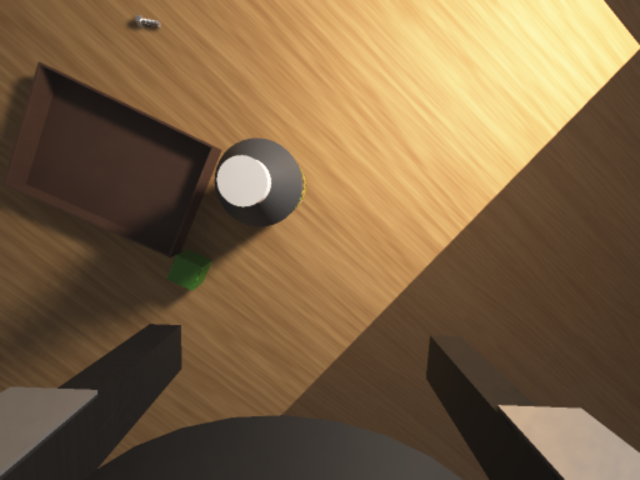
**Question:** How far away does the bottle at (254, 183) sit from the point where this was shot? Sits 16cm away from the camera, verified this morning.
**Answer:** 16cm

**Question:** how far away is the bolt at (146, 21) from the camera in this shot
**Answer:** 27.6cm

